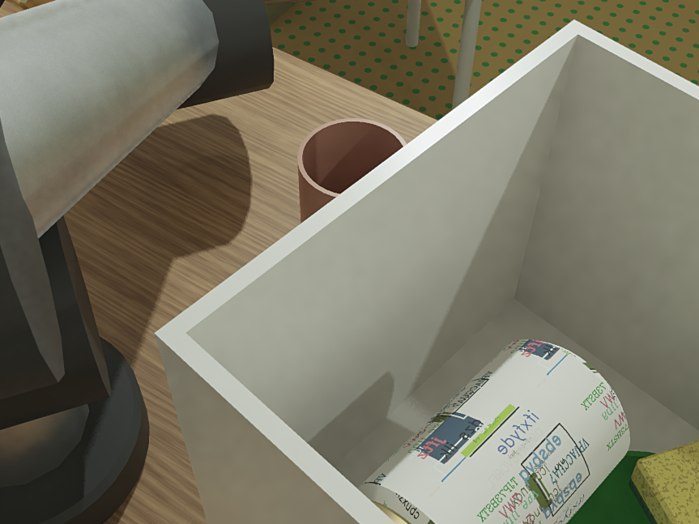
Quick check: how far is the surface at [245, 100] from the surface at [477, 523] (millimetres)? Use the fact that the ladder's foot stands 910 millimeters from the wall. 447
